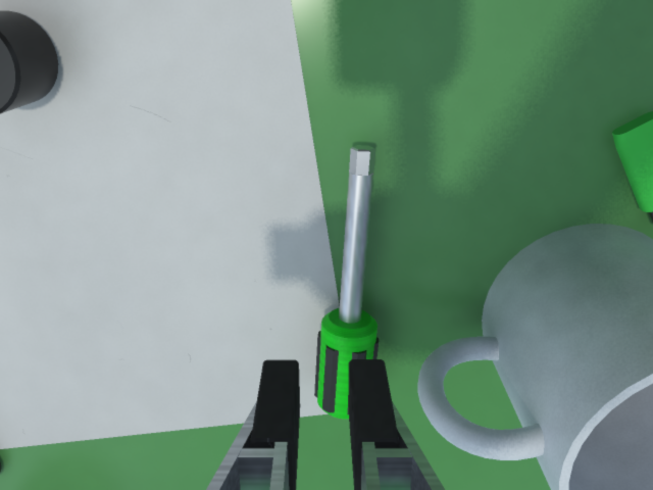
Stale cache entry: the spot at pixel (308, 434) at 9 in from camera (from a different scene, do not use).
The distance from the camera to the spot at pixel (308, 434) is 11.8 in.
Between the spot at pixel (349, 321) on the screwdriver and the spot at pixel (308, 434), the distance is 3.3 in.
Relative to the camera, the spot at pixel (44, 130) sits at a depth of 9.3 in.
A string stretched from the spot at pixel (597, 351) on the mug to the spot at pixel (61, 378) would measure 9.5 in.
